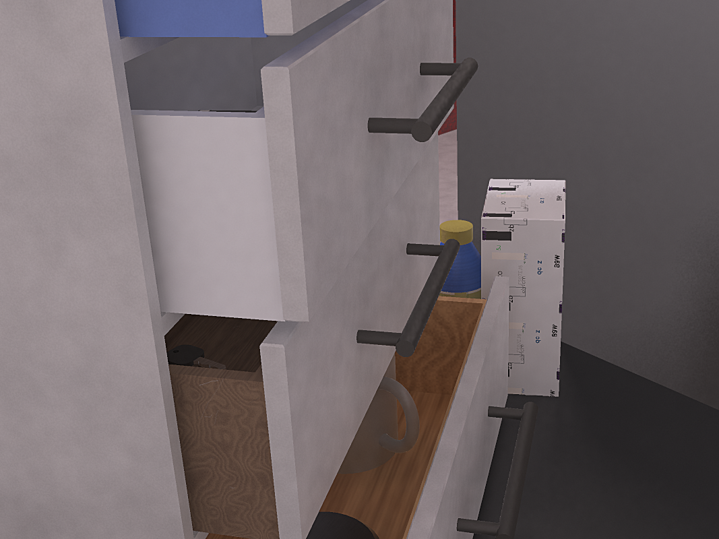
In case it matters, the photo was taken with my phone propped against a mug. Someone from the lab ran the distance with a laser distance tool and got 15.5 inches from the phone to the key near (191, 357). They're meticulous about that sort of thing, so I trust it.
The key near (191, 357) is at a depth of 15.5 inches.
